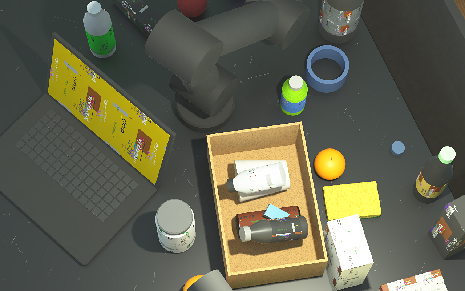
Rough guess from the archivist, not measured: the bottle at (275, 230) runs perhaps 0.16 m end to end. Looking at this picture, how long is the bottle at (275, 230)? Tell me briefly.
Probably 0.14 m.
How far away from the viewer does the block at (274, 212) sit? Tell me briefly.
I'd estimate 2.2 m.
